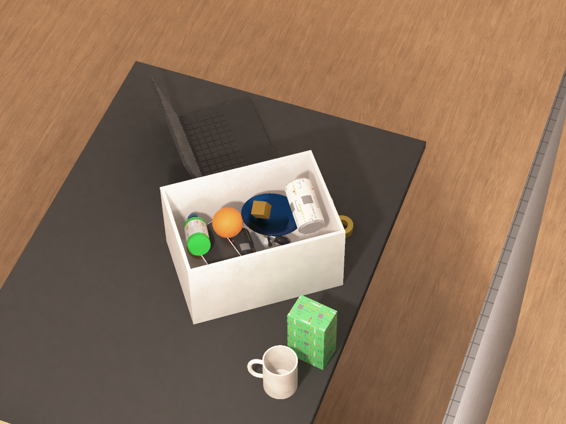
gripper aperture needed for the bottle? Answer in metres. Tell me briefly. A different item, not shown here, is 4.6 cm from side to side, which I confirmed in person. 0.05 m or so.
